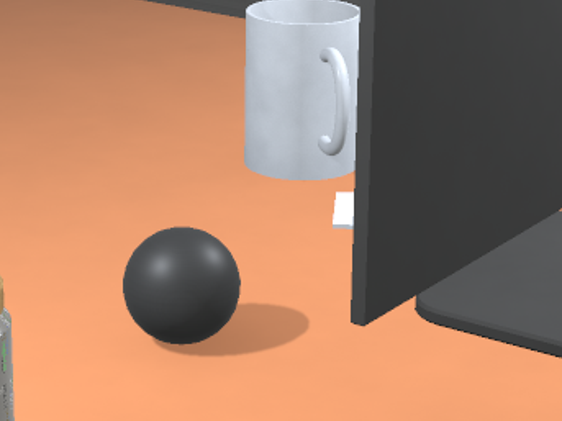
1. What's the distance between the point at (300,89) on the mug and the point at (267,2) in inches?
about 3.5 in
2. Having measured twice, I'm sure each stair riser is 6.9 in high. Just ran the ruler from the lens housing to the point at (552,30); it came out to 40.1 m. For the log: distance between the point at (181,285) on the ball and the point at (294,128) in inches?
about 13 in
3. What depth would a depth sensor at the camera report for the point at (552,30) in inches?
It looks closer to 40.1 in, so I'd double-check that 40.1 m.
